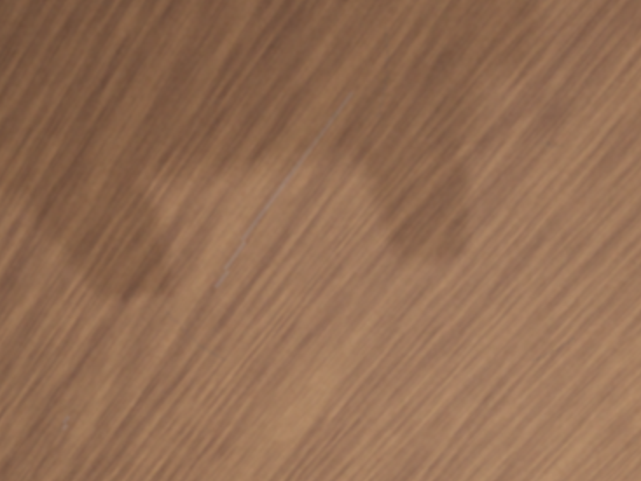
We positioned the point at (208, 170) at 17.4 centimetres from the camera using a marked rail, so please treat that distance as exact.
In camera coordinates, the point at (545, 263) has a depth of 18.7 centimetres.
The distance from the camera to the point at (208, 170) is 17.4 centimetres.
